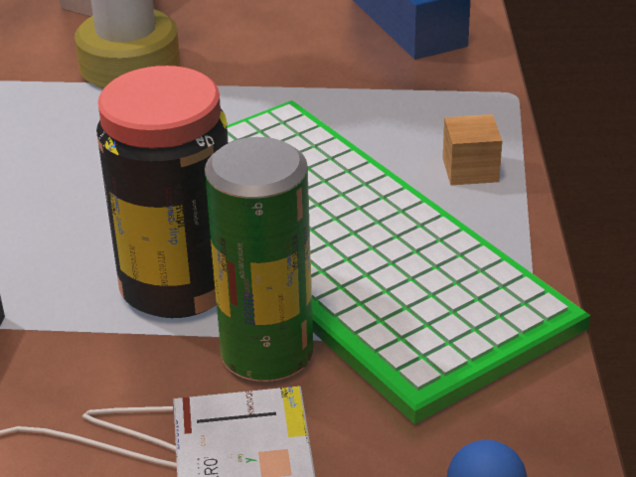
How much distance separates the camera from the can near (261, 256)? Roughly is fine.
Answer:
About 69 cm
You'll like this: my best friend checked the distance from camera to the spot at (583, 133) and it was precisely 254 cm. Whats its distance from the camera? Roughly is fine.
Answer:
254 cm
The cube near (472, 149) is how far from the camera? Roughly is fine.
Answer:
About 86 cm
